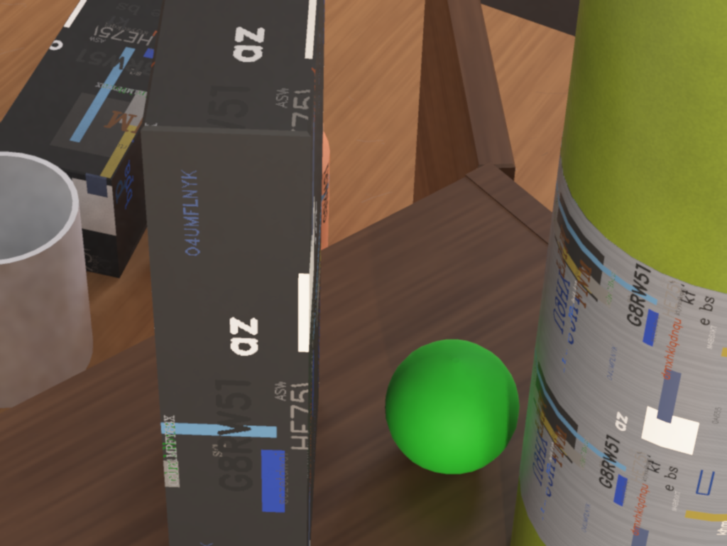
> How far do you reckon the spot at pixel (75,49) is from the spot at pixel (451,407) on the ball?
59 centimeters
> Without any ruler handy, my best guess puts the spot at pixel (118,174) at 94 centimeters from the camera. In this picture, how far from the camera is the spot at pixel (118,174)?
102 centimeters
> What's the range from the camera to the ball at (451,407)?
55 centimeters
